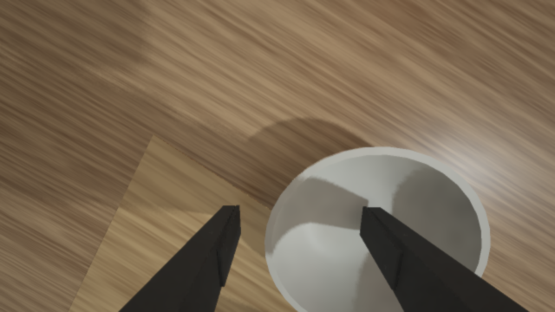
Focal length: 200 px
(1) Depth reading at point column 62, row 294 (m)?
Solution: 0.15 m.
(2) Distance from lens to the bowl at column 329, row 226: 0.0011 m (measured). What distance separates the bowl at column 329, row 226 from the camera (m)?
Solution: 0.0011 m can't be right. It looks like about 0.112 m.
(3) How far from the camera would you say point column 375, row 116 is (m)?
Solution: 0.102 m.
